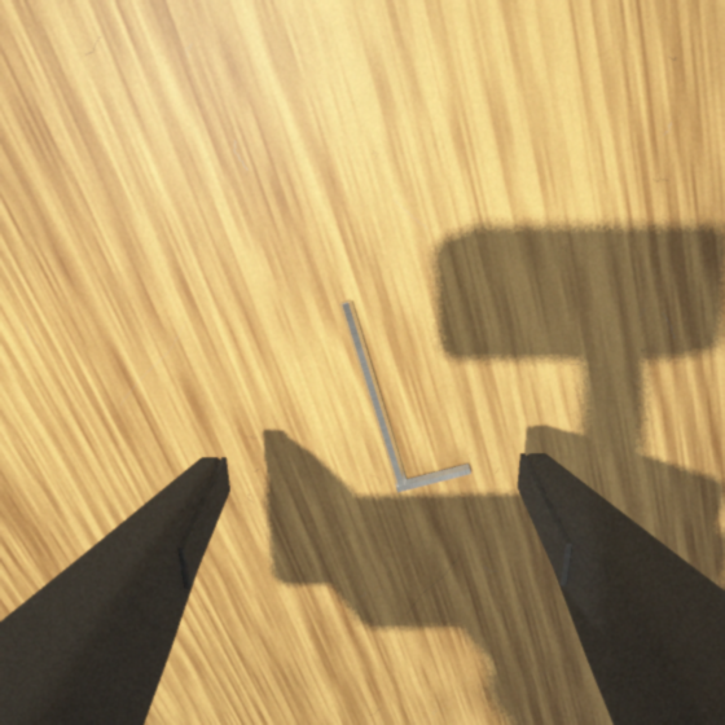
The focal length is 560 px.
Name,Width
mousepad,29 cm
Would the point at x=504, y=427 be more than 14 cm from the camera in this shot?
yes
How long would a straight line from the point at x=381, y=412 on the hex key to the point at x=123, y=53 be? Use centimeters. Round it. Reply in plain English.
Around 12 cm, point to point.
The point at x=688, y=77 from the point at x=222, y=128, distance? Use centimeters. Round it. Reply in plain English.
Roughly 12 cm.
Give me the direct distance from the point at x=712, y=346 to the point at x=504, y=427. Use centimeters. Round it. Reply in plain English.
The distance is about 7 cm.
